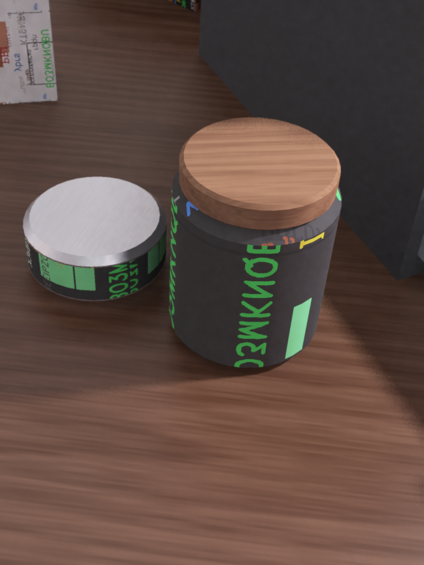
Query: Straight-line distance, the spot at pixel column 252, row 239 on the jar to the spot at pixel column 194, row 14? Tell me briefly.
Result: Close to 463 mm.
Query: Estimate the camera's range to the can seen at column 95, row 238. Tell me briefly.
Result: About 452 mm.
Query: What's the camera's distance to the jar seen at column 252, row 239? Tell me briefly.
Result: Close to 366 mm.
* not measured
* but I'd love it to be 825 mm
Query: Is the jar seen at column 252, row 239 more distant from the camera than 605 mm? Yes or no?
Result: No.
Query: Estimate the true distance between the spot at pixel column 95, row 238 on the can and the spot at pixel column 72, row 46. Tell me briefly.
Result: Straight line: 314 mm.
